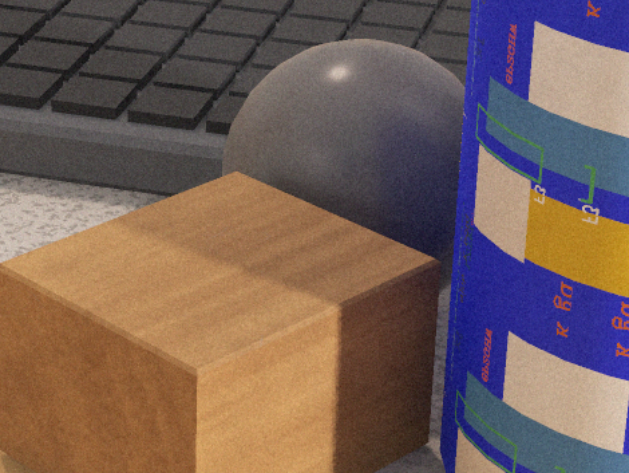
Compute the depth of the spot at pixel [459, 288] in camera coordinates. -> 35.7 centimeters.
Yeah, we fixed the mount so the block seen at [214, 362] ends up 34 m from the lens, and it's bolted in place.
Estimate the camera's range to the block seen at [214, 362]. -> Roughly 33.9 centimeters. The 34 m figure must have the wrong number or unit.
